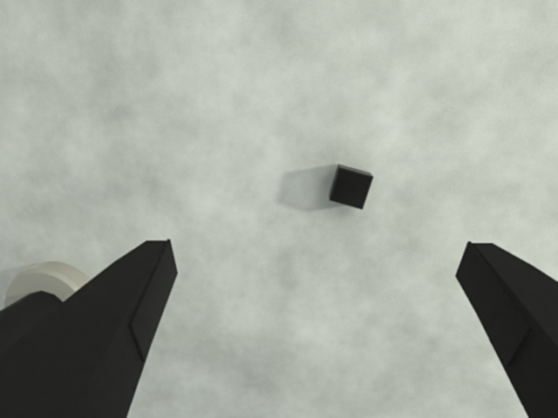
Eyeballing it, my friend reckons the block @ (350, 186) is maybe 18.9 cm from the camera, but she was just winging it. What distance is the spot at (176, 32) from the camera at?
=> 27.1 cm
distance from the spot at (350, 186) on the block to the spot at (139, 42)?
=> 19.9 cm
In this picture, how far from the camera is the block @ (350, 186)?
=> 25.6 cm
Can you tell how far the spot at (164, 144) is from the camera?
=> 29.3 cm
